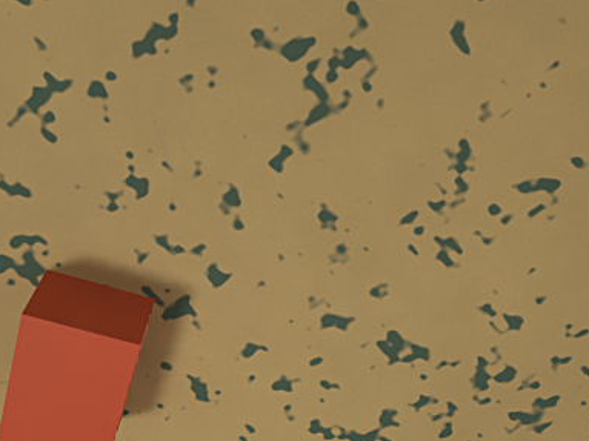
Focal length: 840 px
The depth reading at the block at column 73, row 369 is 25.2 cm.
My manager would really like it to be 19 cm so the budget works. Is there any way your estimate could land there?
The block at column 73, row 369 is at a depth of 25.2 cm.
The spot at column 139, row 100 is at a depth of 23.9 cm.
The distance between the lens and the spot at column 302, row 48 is 23.1 cm.
